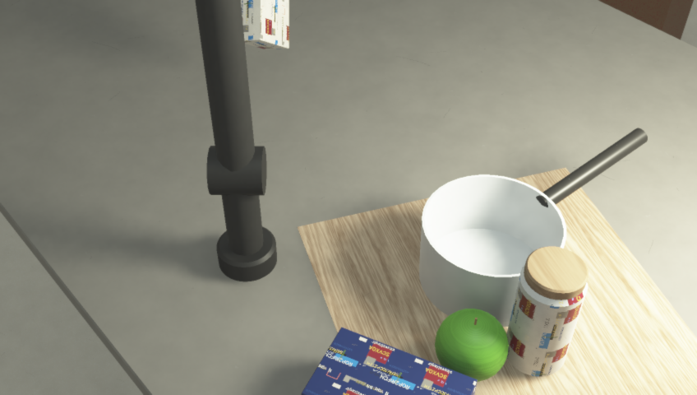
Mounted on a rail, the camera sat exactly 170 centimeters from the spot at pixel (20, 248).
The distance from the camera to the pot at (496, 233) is 79.1 centimeters.
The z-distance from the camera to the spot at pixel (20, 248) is 170 centimeters.
